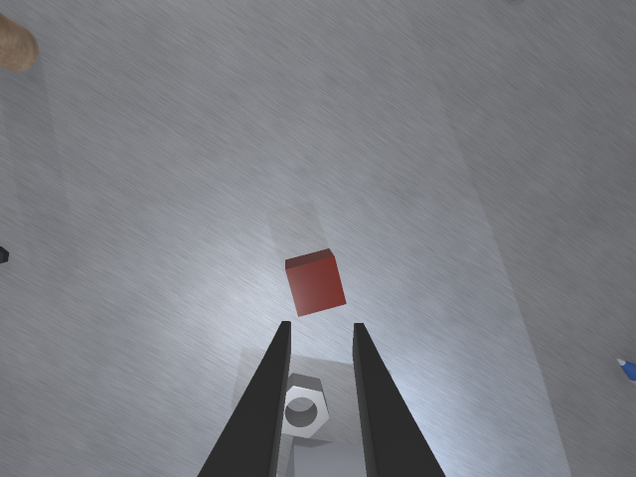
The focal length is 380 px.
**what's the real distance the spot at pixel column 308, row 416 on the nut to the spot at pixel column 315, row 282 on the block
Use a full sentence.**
The vector from the spot at pixel column 308, row 416 on the nut to the spot at pixel column 315, row 282 on the block has a length of 9.7 cm.

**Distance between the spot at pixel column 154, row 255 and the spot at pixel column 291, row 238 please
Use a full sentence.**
The Euclidean distance from the spot at pixel column 154, row 255 to the spot at pixel column 291, row 238 measures 8.5 cm.

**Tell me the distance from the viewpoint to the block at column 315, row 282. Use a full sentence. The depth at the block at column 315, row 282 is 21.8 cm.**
Relative to the camera, the block at column 315, row 282 sits at a depth of 21.8 cm.

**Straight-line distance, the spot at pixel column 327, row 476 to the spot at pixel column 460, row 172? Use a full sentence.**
The vector from the spot at pixel column 327, row 476 to the spot at pixel column 460, row 172 has a length of 20.6 cm.

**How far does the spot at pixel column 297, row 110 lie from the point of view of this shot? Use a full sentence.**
The spot at pixel column 297, row 110 has a depth from the camera of 23.3 cm.

